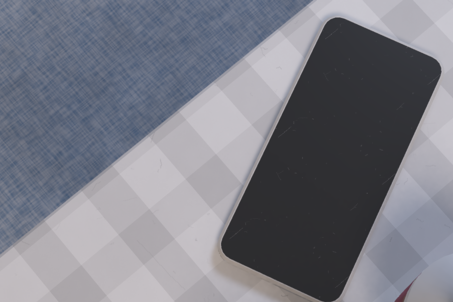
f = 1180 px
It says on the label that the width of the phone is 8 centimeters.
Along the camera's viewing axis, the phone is 70 centimeters out.
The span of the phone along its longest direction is 17 centimeters.
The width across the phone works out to 8 centimeters.
